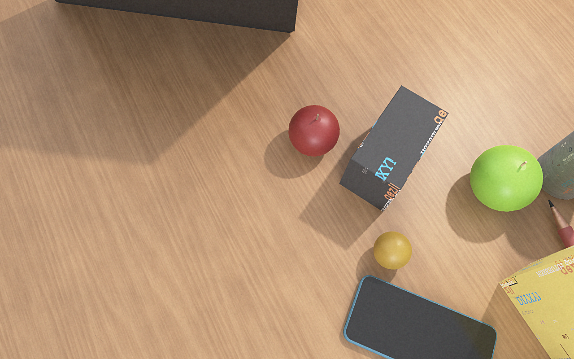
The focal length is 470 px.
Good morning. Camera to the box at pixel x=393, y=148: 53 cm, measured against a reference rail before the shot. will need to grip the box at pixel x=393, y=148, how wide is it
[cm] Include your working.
Distance from the camera ≈ 53.0 cm, as given
Edges: (368, 132), (417, 163)
Span in the image = sqrt((417 - 368)^2 + (163 - 132)^2) = 58 px
Actual span = distance from the camera * span in the image / focal length = 53.0 * 58 / 470 = 6.5 cm
